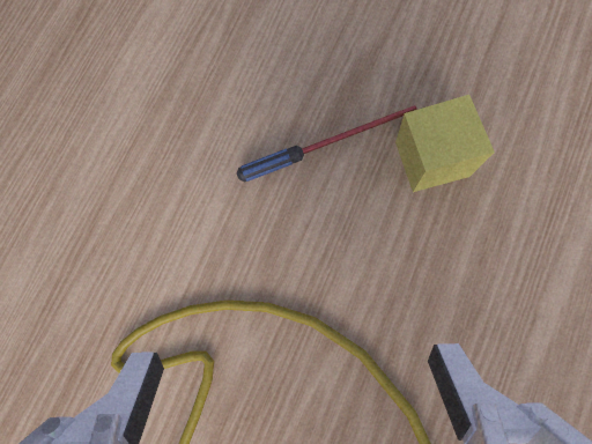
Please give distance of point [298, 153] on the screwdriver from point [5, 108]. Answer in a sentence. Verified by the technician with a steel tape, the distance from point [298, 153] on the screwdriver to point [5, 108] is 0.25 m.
That's given as 0.25 m.
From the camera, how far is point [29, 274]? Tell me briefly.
0.222 m.
